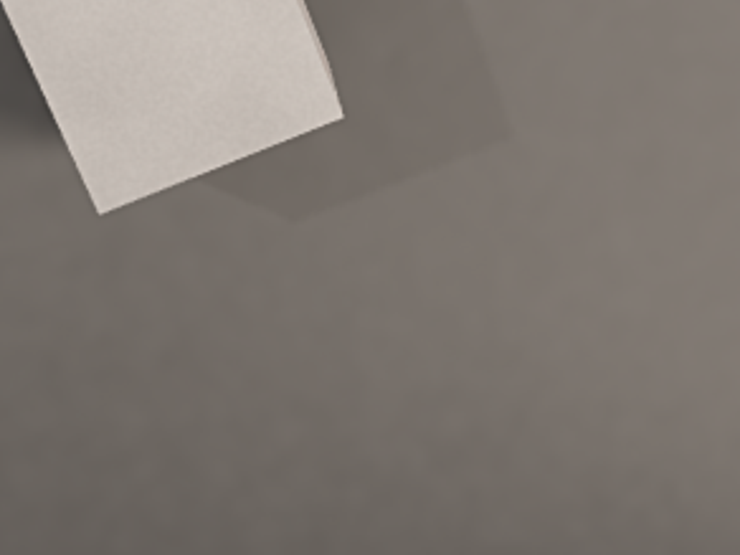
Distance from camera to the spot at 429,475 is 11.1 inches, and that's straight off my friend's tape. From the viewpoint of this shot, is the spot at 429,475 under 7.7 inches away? No.
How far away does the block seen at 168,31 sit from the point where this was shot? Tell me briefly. The camera is 8.4 inches from the block seen at 168,31.
